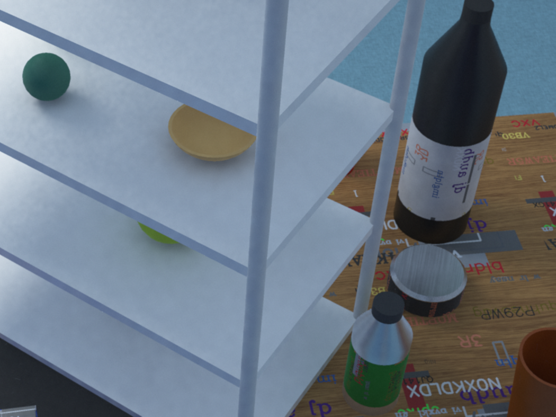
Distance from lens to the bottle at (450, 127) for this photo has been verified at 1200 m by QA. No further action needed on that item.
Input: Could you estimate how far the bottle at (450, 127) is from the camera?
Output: Roughly 1209 millimetres. The 1200 m figure must have the wrong number or unit.
